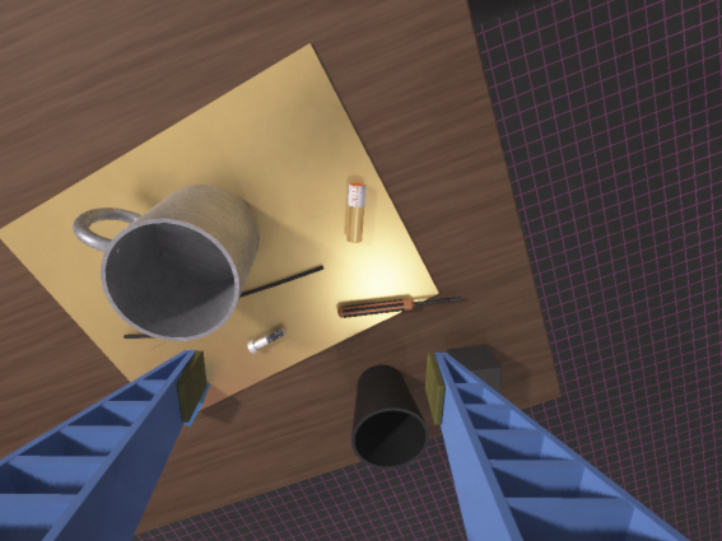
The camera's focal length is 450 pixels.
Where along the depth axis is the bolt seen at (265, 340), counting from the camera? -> 17.1 in.
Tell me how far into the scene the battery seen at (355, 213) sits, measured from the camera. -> 15.2 in.
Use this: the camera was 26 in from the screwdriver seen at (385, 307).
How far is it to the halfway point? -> 13 in.
